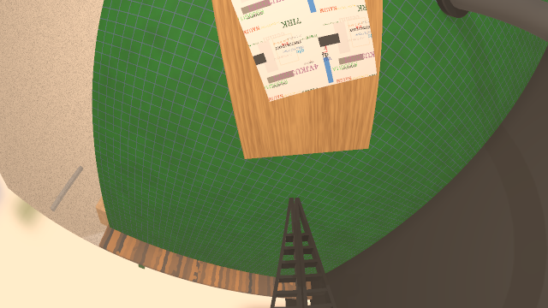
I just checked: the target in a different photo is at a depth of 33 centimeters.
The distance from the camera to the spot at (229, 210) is 60.2 centimeters.
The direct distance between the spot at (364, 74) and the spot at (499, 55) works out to 40.5 centimeters.
